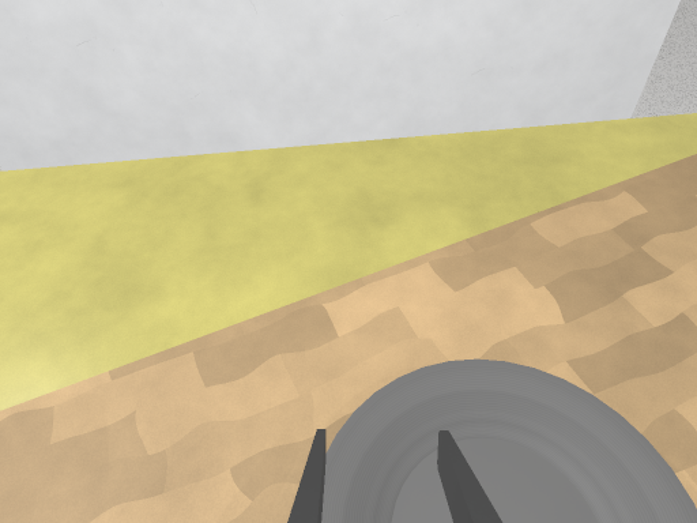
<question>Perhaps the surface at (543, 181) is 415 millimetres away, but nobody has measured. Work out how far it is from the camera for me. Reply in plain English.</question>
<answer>Depth: 352 millimetres.</answer>
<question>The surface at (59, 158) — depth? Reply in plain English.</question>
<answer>It's about 651 millimetres away.</answer>
